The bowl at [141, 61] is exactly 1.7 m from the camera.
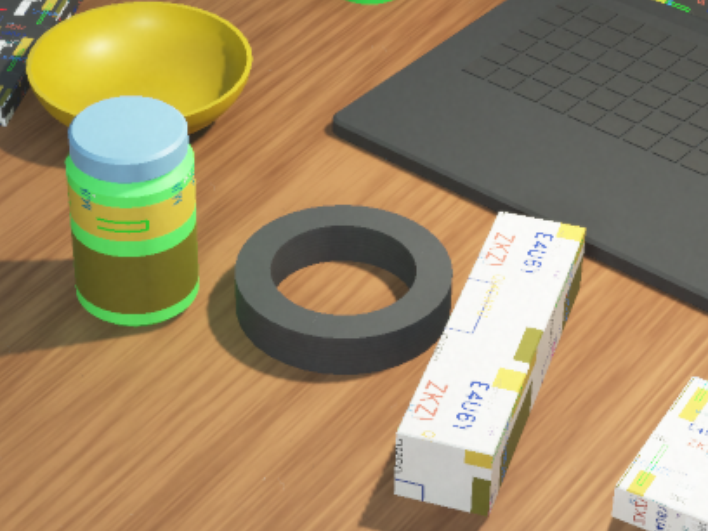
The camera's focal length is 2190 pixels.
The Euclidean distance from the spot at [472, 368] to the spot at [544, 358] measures 0.073 m.
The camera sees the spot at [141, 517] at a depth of 1.315 m.
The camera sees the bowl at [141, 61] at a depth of 1.7 m.
